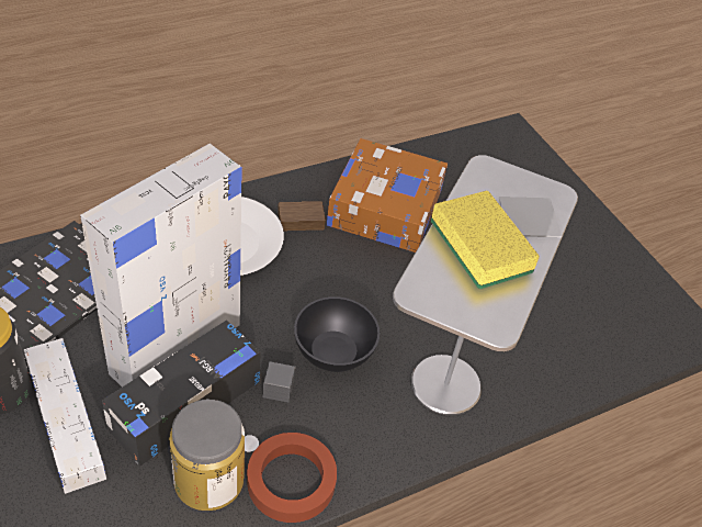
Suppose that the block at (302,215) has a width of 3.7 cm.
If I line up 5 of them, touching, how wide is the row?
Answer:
That comes to 18.5 cm.
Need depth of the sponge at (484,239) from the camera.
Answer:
It's 77.6 cm away.
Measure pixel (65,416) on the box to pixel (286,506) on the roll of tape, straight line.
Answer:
Straight line: 24 cm.
